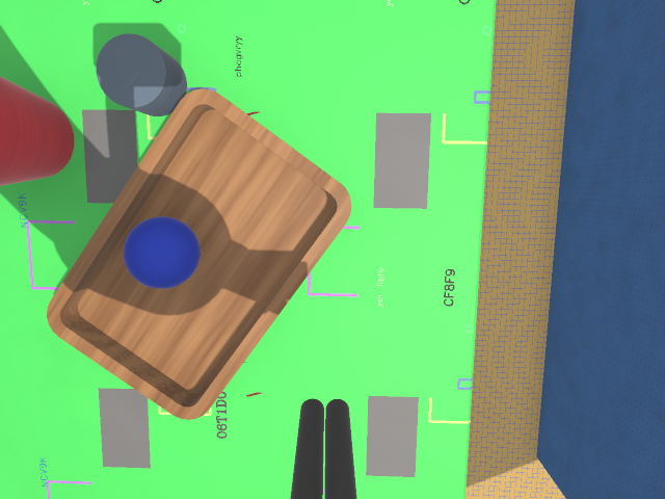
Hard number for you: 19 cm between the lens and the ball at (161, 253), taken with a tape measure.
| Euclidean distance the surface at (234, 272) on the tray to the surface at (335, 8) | 13.1 cm |
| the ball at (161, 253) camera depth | 19 cm |
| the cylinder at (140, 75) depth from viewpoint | 18.9 cm |
